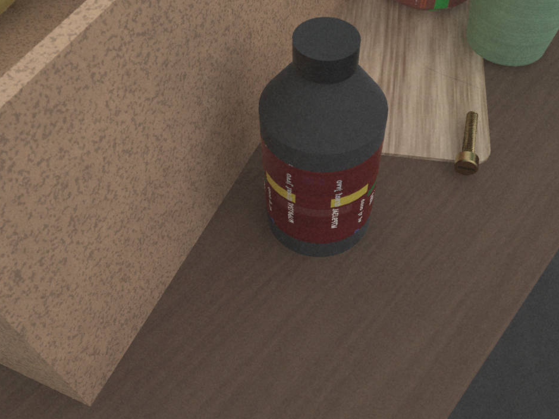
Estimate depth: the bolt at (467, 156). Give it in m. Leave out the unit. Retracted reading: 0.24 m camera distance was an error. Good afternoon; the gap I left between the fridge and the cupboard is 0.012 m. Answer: 0.355
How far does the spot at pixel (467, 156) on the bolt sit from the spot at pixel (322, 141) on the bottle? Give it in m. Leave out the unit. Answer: 0.138
